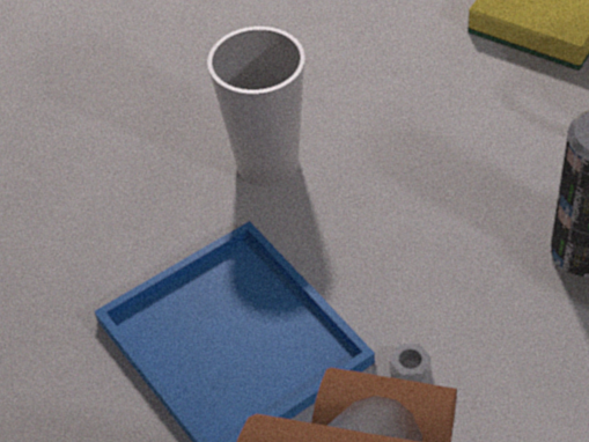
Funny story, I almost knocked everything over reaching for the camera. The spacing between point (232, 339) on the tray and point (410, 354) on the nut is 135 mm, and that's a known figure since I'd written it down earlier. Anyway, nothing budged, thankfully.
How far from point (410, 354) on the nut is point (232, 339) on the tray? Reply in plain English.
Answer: The segment joining point (232, 339) on the tray and point (410, 354) on the nut has a length of 135 mm.
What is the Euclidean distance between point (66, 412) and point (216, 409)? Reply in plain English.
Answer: A string stretched from point (66, 412) to point (216, 409) would measure 110 mm.
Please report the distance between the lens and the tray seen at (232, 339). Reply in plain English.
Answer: The distance between the lens and the tray seen at (232, 339) is 951 mm.
